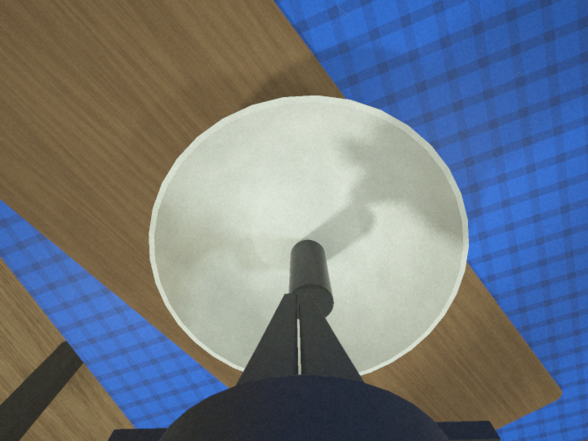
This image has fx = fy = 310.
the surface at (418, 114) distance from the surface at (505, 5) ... 7cm
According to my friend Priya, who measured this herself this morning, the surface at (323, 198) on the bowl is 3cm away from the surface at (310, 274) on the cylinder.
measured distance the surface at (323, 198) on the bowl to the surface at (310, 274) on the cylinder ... 3cm
